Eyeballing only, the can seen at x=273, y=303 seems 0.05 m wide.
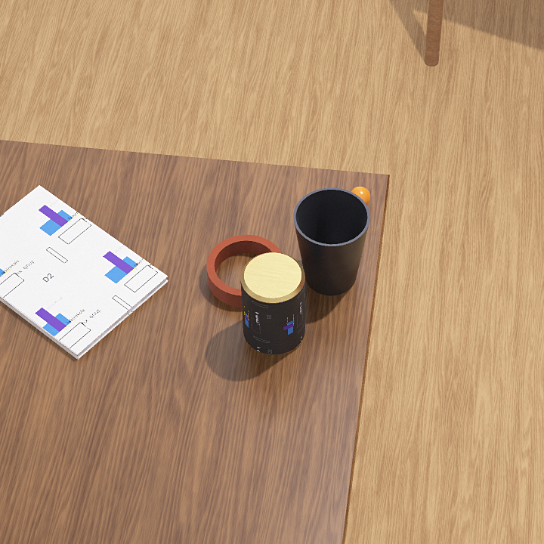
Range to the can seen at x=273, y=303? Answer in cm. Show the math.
Real size ≈ 7.2 cm
Edge pixels: (242, 303), (304, 303)
Size in the image = 304 - 242 = 62 px
Focal length ≈ 1680 px
Distance from the camera = focal length * real size / size in the image = 1680 * 7.2 / 62 = 195.1 cm
